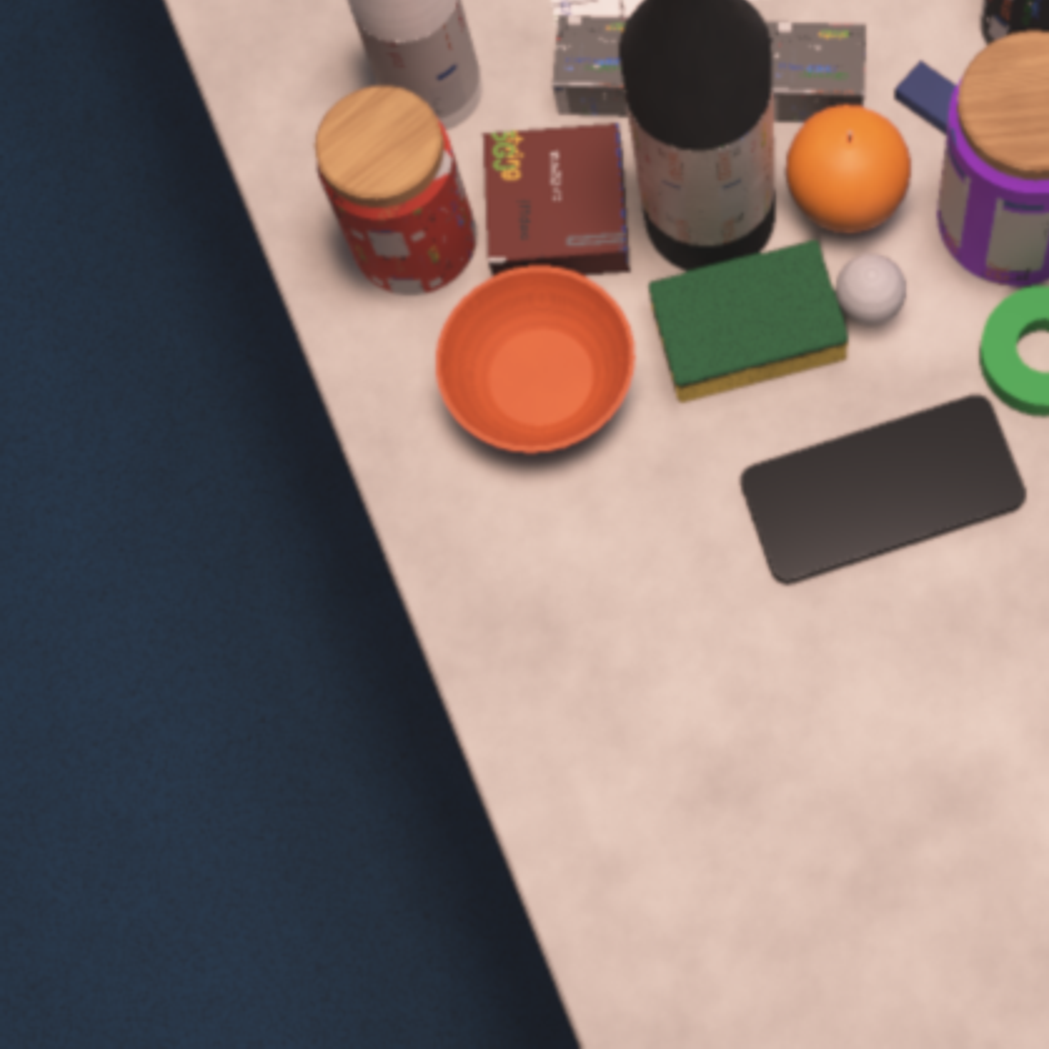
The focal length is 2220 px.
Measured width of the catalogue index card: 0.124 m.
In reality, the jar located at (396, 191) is 0.066 m wide.
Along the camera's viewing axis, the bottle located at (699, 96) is 1.076 m out.
